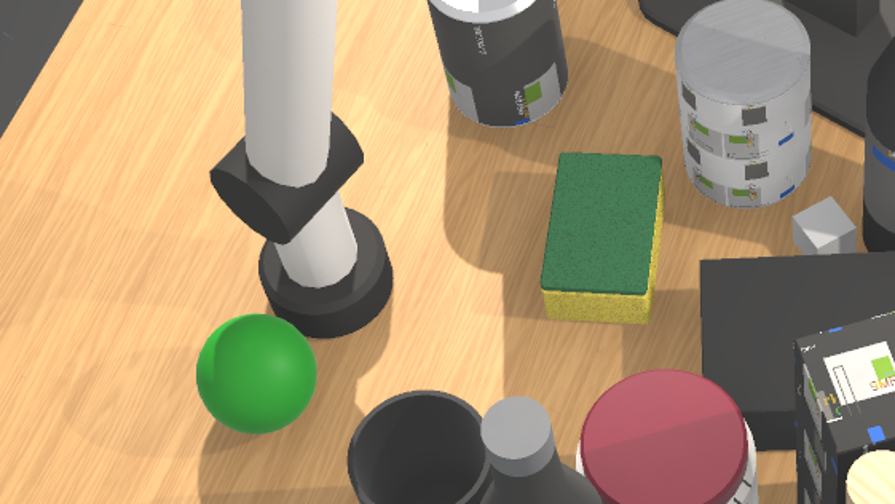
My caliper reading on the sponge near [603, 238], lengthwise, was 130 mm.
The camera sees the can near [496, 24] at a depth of 1547 mm.
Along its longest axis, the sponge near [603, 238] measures 130 mm.
